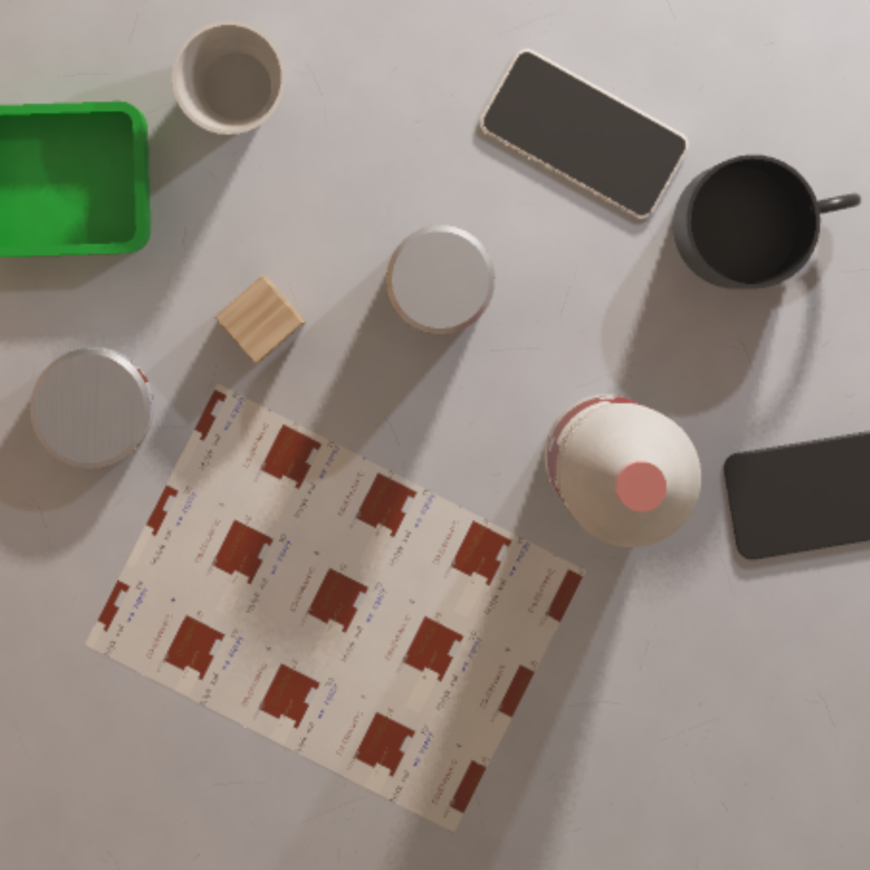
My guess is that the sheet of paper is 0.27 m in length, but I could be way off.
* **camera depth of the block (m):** 1.83
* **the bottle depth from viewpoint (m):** 1.56
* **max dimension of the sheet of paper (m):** 0.3
